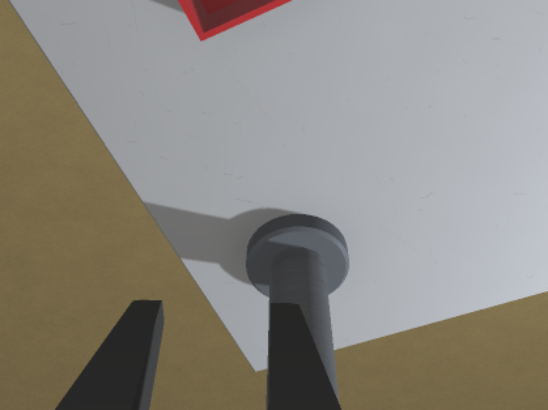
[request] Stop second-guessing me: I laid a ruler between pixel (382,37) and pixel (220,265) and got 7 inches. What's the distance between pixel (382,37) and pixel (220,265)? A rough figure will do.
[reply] 7 inches.
